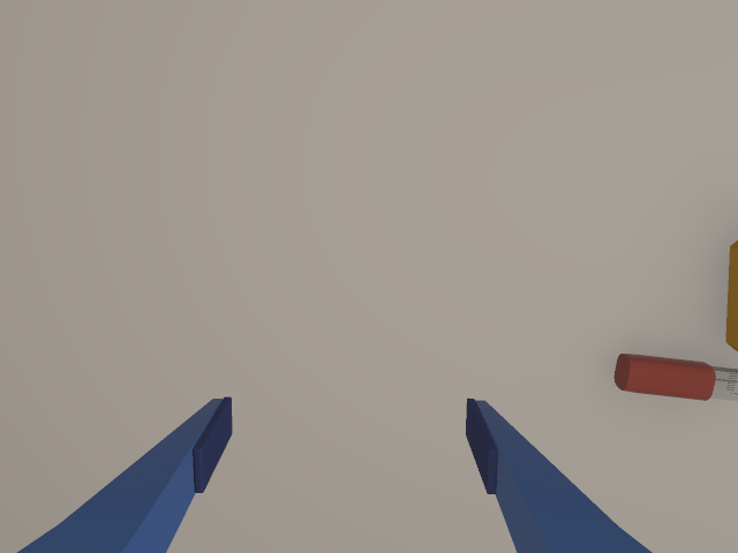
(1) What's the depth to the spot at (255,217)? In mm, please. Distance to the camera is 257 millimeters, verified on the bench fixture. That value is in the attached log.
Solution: It's 257 mm away.
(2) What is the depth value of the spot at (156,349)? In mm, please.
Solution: It's 267 mm away.
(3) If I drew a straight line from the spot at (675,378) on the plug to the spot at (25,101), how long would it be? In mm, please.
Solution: I get 278 mm.
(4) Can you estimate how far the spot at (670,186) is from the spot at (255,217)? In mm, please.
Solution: I get 166 mm.
